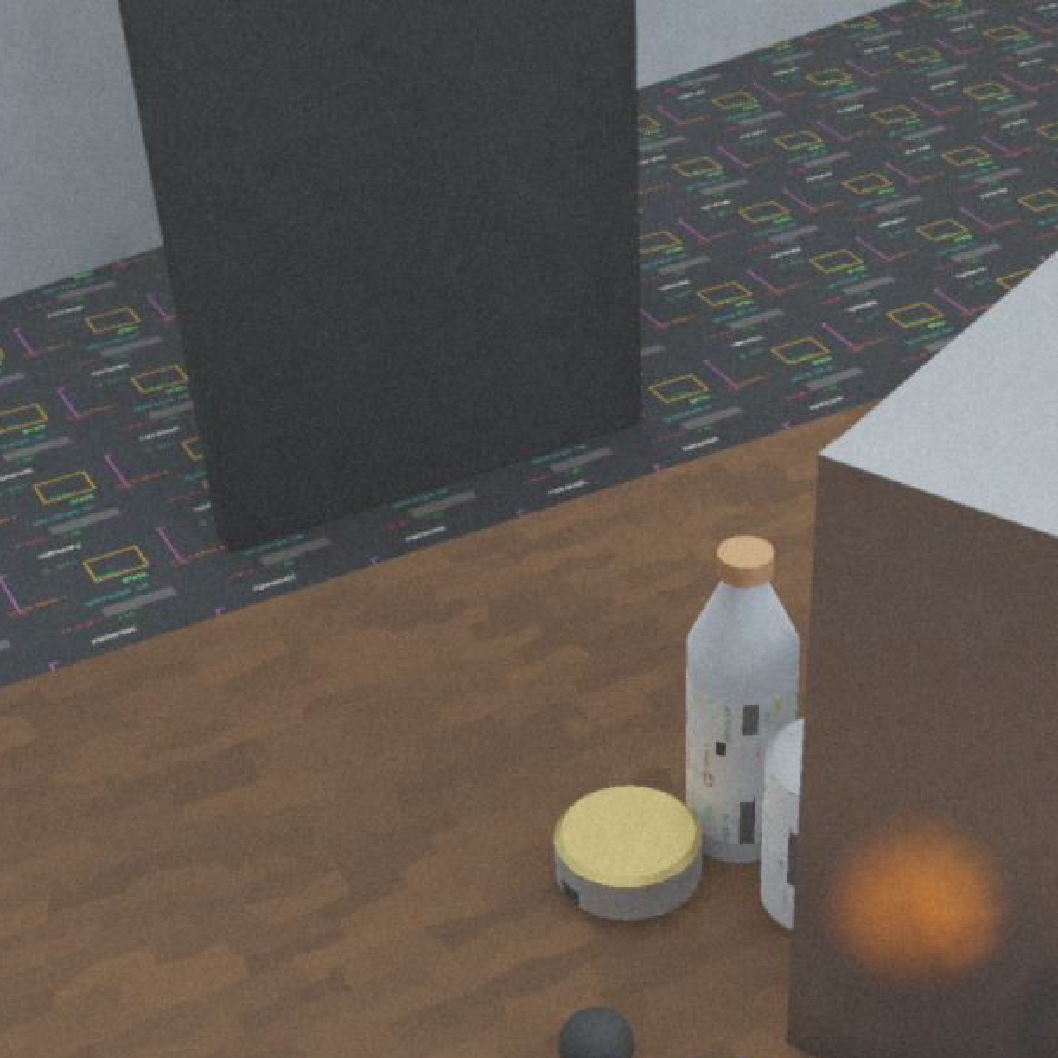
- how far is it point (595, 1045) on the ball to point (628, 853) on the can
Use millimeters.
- ~143 millimeters
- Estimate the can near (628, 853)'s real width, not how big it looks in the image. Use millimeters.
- Around 82 millimeters across.
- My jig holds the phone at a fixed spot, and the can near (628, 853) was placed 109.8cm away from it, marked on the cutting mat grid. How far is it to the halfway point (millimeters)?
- Going by the figure you gave, it's 549 millimeters.
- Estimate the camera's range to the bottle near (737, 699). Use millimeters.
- Depth: 1061 millimeters.
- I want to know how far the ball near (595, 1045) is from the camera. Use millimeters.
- Depth: 991 millimeters.
